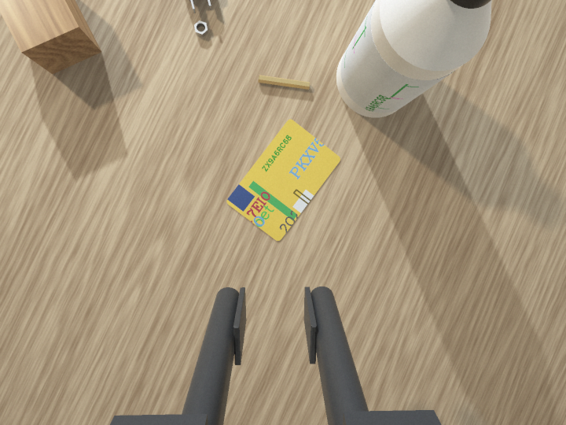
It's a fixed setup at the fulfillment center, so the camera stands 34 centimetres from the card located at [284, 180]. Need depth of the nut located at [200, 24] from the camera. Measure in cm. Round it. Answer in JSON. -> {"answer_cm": 33}
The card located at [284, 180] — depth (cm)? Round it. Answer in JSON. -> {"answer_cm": 34}
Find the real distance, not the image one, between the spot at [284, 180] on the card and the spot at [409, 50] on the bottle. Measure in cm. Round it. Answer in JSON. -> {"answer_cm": 15}
